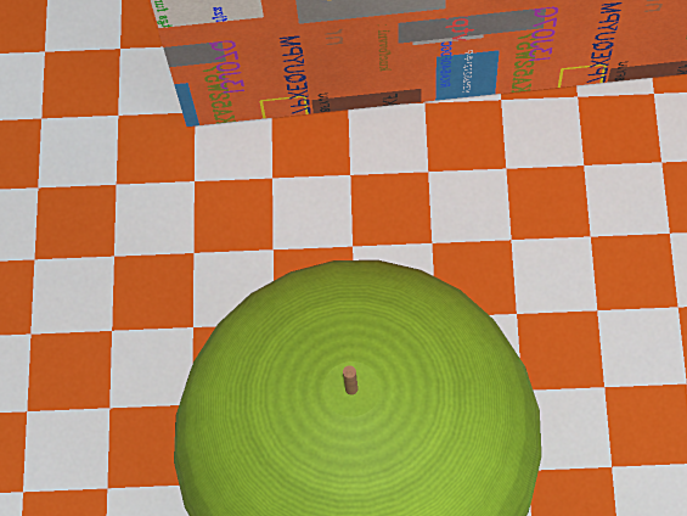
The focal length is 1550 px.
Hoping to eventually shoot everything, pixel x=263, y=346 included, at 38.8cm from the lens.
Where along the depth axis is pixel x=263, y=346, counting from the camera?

31cm

